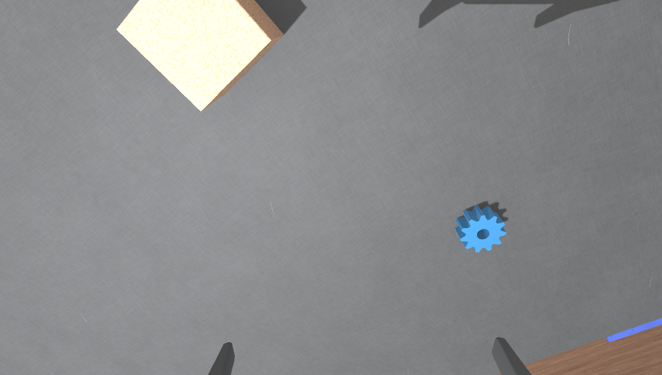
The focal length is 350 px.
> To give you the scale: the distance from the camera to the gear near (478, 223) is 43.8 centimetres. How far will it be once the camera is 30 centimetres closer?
13.8 centimetres
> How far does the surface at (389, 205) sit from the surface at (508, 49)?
22 centimetres
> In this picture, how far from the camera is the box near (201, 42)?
30.6 centimetres
